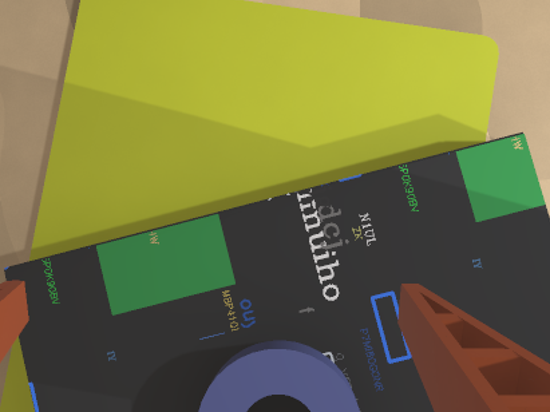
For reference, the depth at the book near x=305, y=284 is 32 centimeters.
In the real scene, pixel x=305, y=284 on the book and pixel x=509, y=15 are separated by 21.4 centimeters, point to point.
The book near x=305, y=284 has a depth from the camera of 32 centimeters.
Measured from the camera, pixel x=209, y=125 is 35.8 centimeters away.
